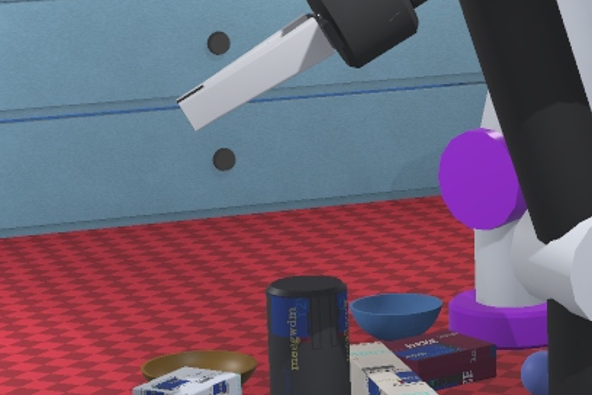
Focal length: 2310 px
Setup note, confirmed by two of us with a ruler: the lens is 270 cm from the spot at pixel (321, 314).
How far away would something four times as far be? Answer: That comes to 1080 cm.
